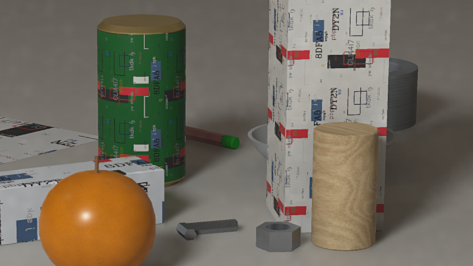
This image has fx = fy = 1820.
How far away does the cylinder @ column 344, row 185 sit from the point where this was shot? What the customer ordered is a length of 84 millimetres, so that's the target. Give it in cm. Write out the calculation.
True size ≈ 8.5 cm
Endpoints: (342, 250), (346, 122)
Apparent size = √((346 − 342)² + (250 − 122)²) = 128 px
Depth = focal length × true size ÷ apparent size = 1820 × 8.5 ÷ 128 = 120.9 cm
